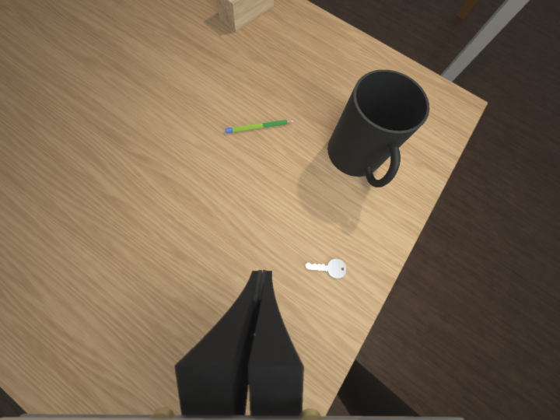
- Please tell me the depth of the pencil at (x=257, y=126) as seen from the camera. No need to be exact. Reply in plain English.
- The pencil at (x=257, y=126) has a depth from the camera of 34 cm.
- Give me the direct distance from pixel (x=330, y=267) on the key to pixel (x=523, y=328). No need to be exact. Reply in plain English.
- The segment joining pixel (x=330, y=267) on the key and pixel (x=523, y=328) has a length of 161 cm.
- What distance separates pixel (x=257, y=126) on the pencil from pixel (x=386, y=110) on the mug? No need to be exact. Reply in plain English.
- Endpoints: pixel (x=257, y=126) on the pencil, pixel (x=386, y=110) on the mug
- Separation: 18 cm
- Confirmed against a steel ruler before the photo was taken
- The segment joining pixel (x=257, y=126) on the pencil and pixel (x=386, y=110) on the mug has a length of 18 cm.
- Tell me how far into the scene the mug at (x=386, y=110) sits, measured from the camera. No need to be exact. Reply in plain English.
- The mug at (x=386, y=110) has a depth from the camera of 31 cm.
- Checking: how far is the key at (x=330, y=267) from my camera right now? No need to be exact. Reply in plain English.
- The distance from the camera to the key at (x=330, y=267) is 29 cm.
